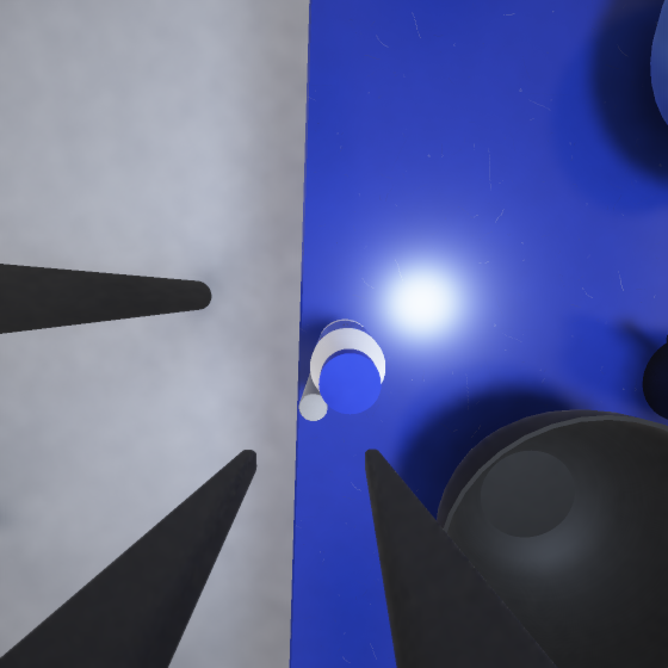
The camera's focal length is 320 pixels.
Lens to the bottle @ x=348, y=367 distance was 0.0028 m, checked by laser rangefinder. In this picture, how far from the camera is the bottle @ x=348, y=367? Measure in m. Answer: That 0.0028 m doesn't fit this picture. I'd estimate 0.152 m.
